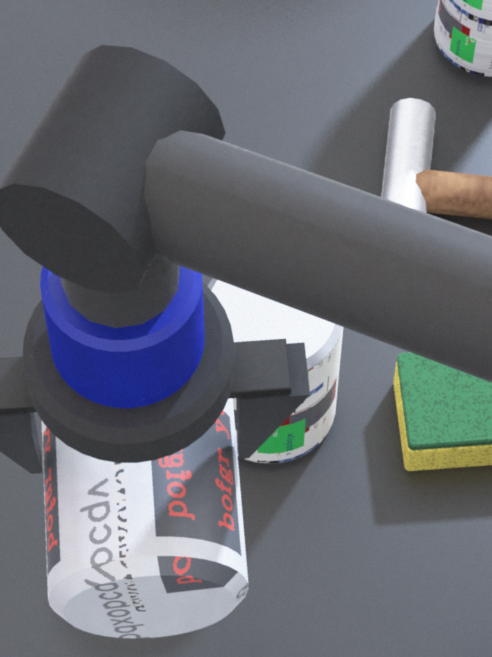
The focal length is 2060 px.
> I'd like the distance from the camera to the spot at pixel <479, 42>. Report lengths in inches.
48.2 in
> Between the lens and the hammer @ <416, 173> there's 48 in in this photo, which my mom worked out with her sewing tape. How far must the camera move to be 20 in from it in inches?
28 in
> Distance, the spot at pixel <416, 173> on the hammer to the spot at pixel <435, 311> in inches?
23.1 in
